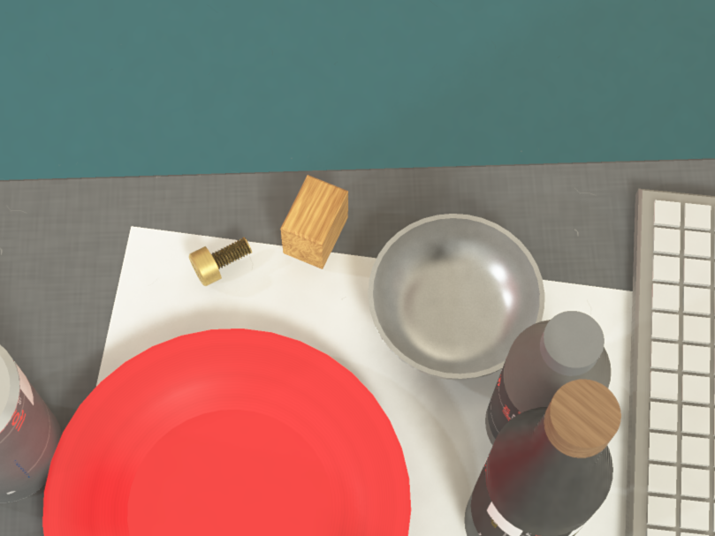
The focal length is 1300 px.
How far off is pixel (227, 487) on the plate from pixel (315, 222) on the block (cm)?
16.7 centimeters
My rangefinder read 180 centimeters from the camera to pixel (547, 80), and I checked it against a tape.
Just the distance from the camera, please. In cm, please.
180 centimeters
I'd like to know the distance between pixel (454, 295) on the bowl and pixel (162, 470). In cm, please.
22 centimeters
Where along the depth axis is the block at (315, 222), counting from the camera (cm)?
83.1 centimeters
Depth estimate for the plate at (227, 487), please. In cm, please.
80.5 centimeters
